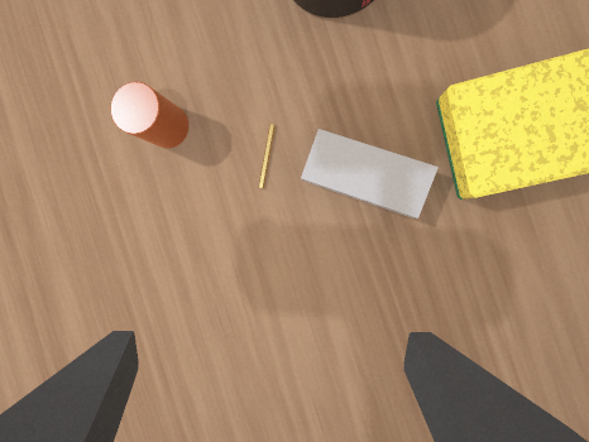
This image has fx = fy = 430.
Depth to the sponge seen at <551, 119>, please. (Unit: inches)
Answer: approx. 10.3 inches
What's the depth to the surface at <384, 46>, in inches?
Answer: approx. 11.8 inches
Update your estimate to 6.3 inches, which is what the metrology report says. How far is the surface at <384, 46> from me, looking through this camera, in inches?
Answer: 6.3 inches
